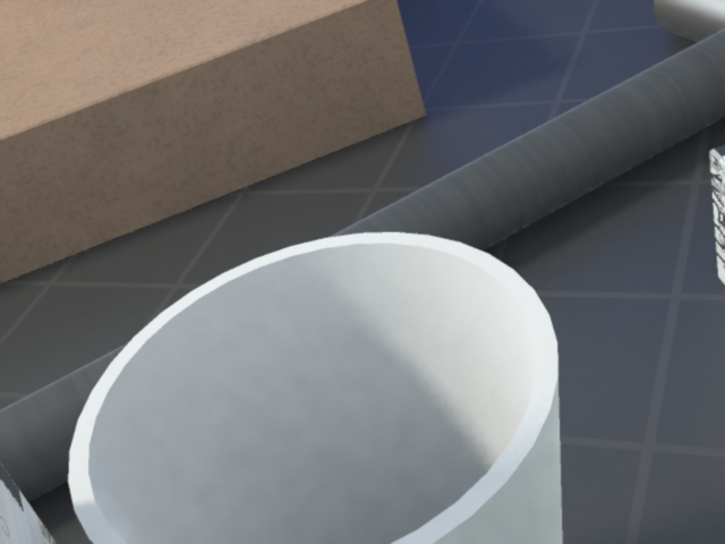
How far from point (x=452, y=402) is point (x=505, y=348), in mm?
25

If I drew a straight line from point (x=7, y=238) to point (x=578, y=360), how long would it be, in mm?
208

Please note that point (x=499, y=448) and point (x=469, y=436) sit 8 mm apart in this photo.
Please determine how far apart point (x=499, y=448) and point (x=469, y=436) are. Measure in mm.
8

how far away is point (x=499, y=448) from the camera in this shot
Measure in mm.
193

